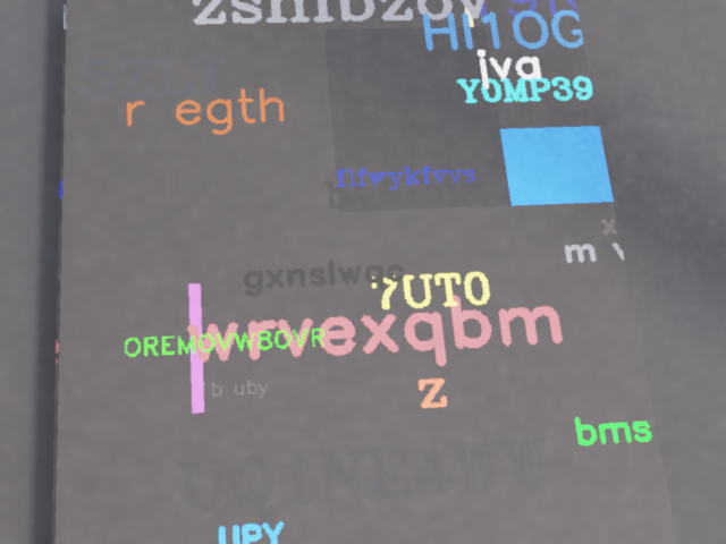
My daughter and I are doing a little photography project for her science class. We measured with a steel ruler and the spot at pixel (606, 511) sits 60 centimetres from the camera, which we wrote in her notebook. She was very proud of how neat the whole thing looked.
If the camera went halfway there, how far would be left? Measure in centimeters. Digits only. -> 30
